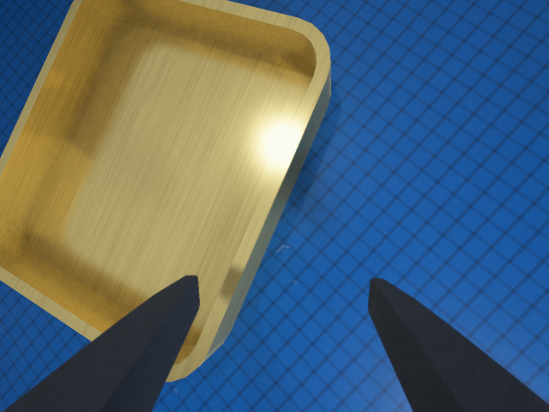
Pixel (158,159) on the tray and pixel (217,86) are 6.4 cm apart.
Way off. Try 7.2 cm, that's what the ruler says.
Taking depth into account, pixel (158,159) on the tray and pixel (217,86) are 7.2 cm apart.
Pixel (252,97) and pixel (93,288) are 18.9 cm apart.
